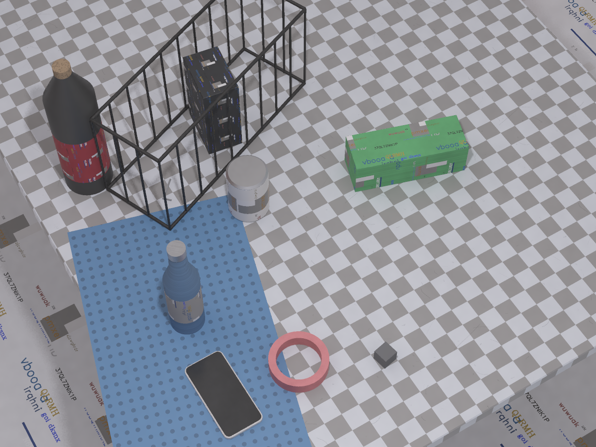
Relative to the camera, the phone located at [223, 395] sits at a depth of 1.96 metres.
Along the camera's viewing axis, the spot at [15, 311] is 2.82 metres out.
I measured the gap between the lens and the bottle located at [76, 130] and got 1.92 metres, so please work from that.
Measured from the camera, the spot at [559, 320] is 1.94 metres away.
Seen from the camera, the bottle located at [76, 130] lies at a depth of 1.92 metres.
